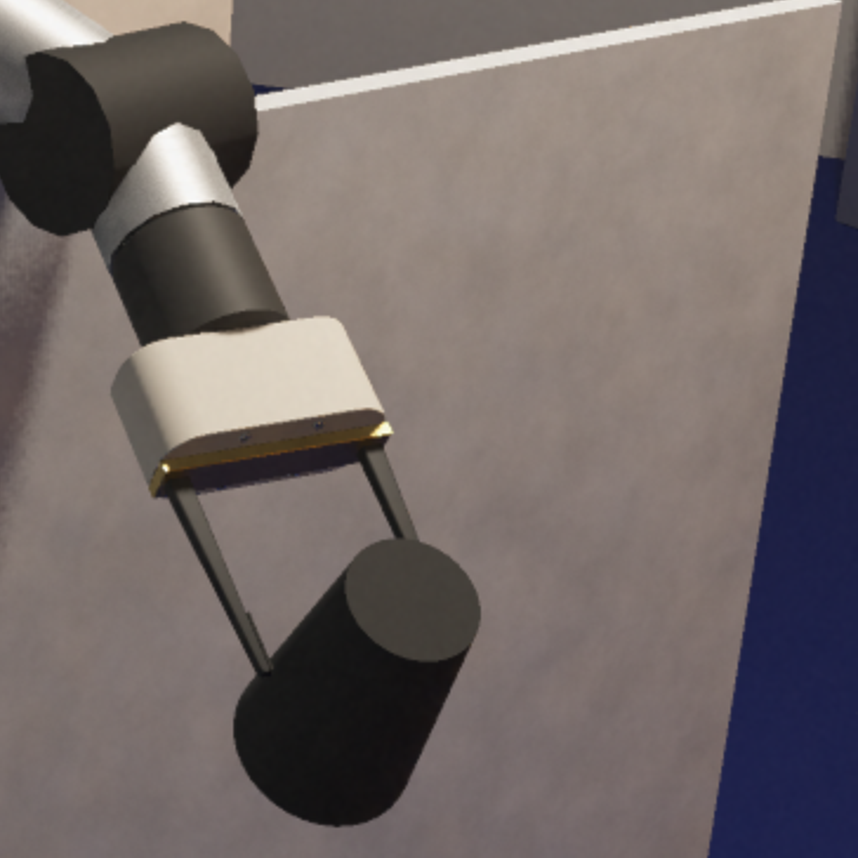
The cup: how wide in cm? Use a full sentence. The cup measures 6.6 cm across.
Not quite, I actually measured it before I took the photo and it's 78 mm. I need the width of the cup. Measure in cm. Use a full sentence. In reality, the cup is 7.8 cm wide.
